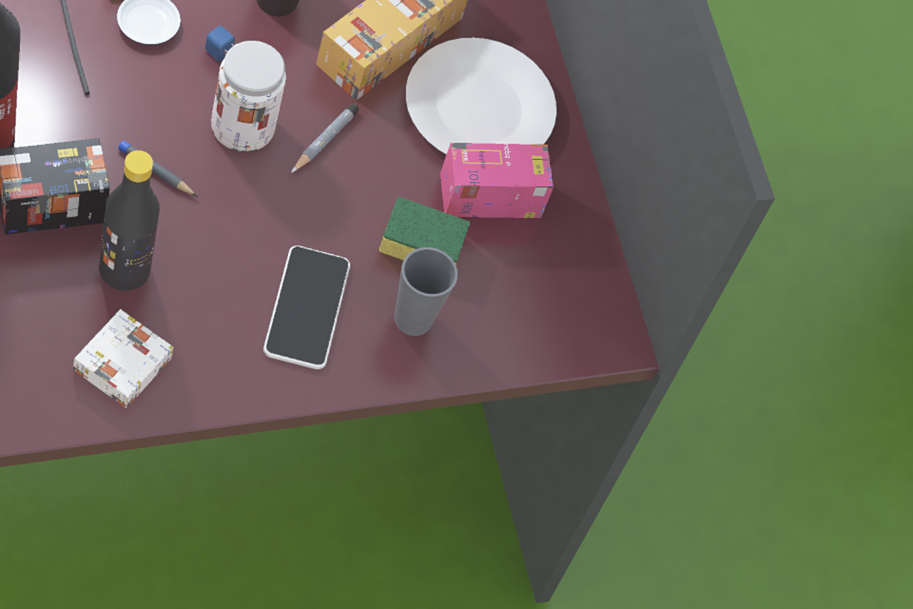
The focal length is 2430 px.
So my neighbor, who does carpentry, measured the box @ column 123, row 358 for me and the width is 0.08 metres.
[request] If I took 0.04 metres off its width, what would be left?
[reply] 0.04 metres
